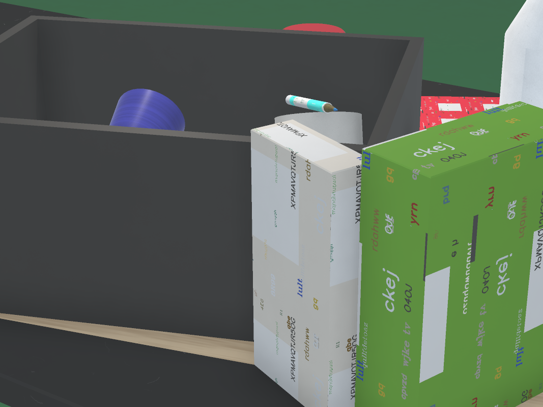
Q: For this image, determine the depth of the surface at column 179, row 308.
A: About 91 cm.
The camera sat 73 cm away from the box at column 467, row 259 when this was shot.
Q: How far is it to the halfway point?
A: 36.5 cm.
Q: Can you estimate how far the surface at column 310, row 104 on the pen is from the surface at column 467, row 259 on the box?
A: About 34.9 cm.
